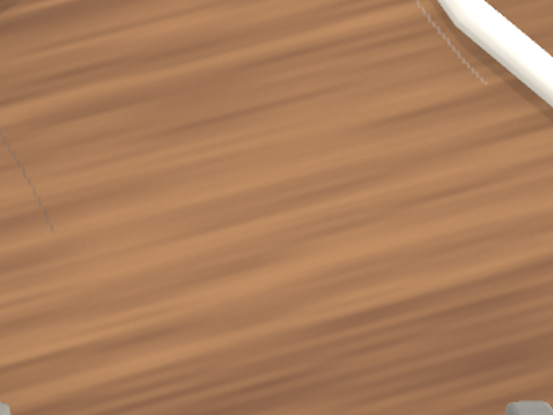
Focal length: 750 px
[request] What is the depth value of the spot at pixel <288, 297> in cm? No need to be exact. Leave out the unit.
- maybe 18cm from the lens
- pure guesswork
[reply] 14
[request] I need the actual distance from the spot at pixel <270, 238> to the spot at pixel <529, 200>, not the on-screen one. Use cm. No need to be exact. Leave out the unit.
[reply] 5
